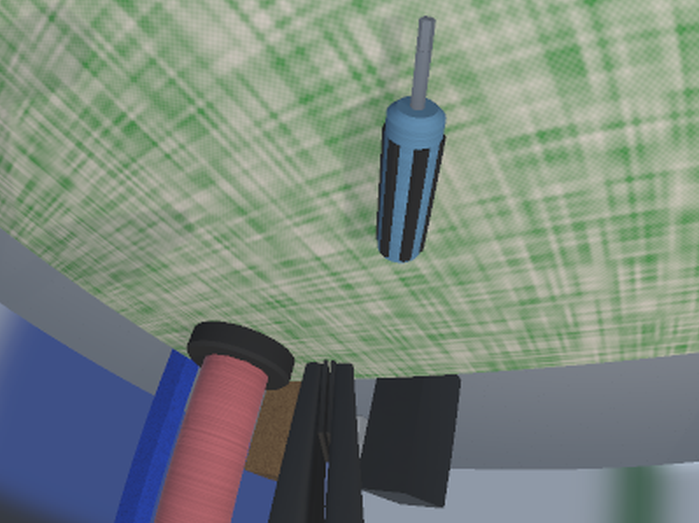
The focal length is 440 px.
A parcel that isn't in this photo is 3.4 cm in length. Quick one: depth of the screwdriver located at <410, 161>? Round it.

14 cm.

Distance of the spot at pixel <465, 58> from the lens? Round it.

12 cm.

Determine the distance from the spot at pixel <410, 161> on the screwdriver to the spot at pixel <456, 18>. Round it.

5 cm.

